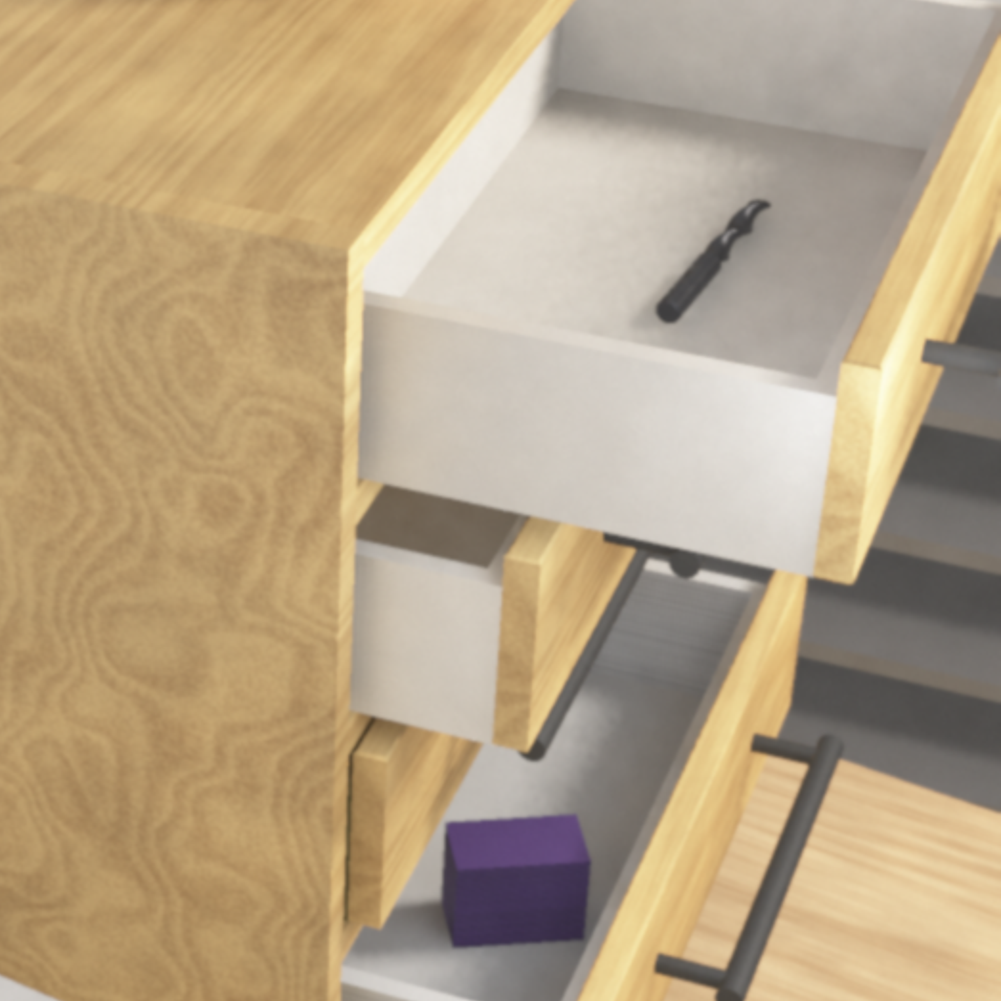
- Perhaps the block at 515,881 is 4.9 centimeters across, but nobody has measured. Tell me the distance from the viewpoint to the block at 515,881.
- The distance between the lens and the block at 515,881 is 114.8 centimeters.
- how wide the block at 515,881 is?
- The block at 515,881 has a width of 5.7 centimeters.
